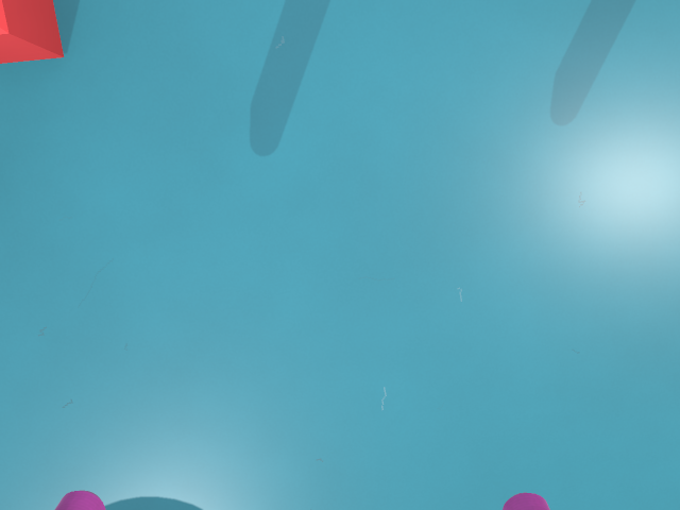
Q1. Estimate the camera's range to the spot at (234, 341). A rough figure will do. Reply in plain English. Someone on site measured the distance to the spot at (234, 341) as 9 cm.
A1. The z-distance from the camera to the spot at (234, 341) is 9 cm.

